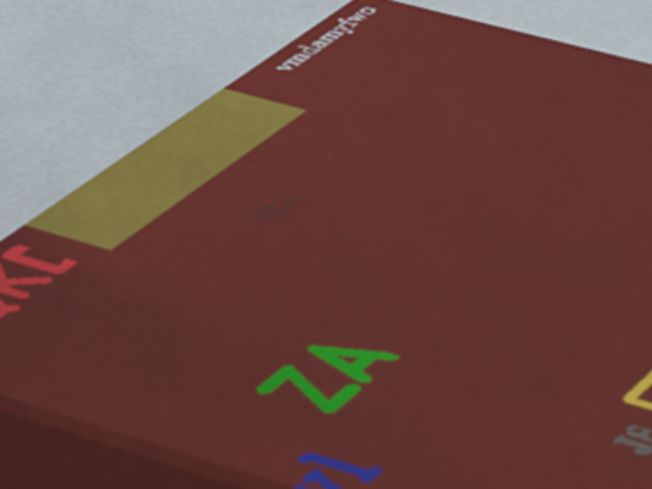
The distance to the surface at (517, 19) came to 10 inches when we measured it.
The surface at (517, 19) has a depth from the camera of 10 inches.
